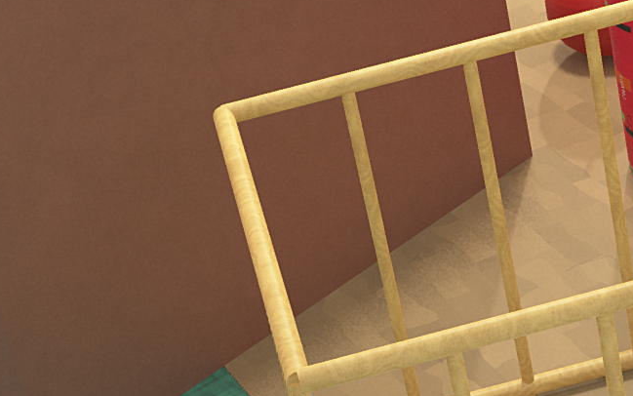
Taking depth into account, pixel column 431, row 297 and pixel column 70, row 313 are 6.8 inches apart.
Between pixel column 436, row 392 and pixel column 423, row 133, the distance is 5.8 inches.
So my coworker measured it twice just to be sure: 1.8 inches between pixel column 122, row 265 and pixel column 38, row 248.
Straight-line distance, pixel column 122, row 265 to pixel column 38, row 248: 1.8 inches.
